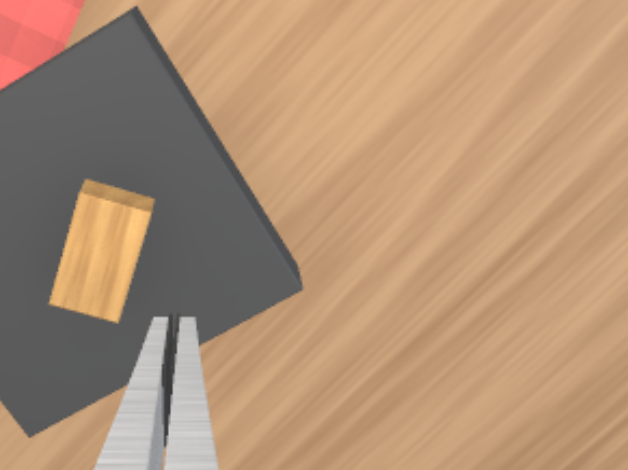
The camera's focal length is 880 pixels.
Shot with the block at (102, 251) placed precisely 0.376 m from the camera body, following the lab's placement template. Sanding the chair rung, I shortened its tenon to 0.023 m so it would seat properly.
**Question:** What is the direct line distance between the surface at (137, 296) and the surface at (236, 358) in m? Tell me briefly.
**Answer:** Straight line: 0.076 m.

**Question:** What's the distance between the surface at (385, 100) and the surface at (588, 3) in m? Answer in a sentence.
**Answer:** It comes to 0.101 m.

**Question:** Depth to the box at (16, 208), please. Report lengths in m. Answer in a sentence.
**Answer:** It's 0.386 m away.

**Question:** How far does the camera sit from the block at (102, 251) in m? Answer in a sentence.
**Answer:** The depth is 0.376 m.

